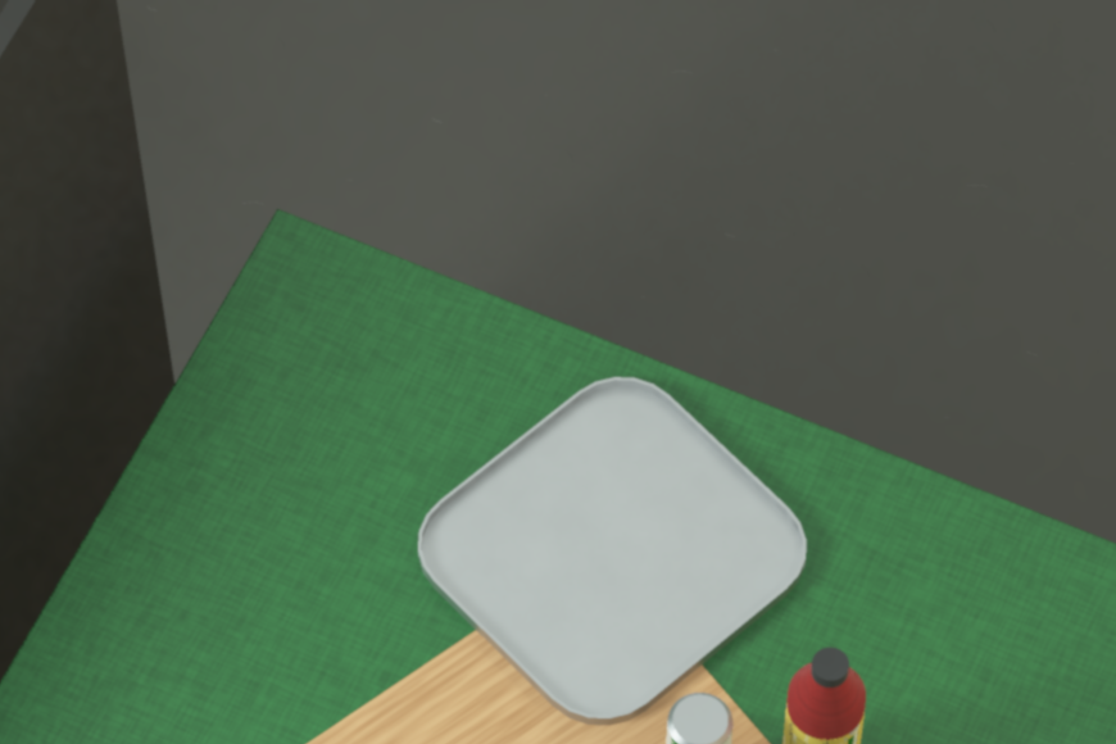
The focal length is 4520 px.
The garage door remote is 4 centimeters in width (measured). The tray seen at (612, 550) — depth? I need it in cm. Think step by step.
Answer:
True size ≈ 27.5 cm
Opposite edges: (493, 646), (729, 452)
Apparent size = √((729 - 493)² + (646 - 452)²) = 306 px
Depth = focal length · true size / apparent size = 4520 · 27.5 / 306 = 406.2 cm
